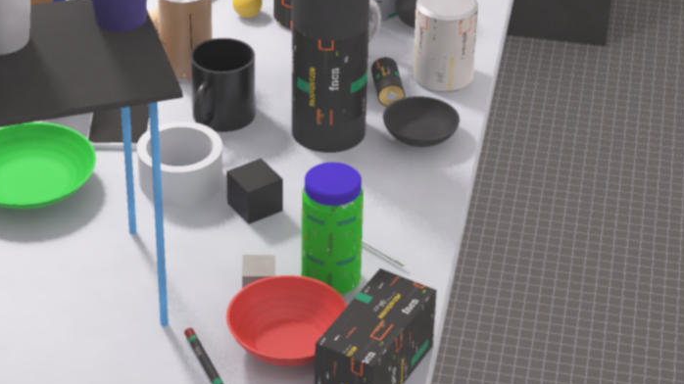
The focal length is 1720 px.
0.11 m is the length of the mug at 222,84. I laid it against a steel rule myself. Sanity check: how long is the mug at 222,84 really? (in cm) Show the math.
True size = 11.0 cm (your figure)
Answer: 11.0 cm
